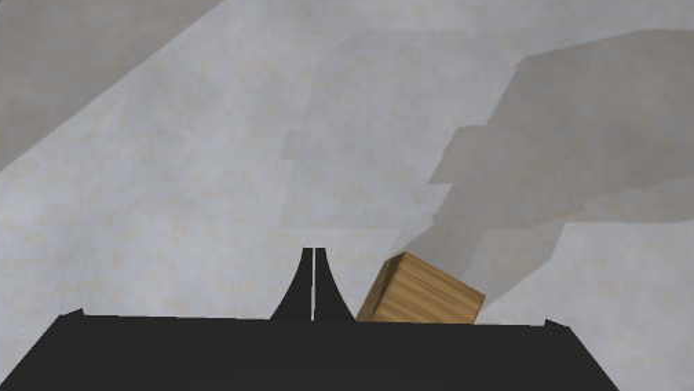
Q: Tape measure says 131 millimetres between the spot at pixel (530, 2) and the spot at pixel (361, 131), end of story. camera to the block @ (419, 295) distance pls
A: That's 159 millimetres.
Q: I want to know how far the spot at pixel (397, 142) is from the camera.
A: The camera is 223 millimetres from the spot at pixel (397, 142).
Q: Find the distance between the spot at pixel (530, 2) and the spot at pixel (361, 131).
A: The stated value is 131 millimetres.
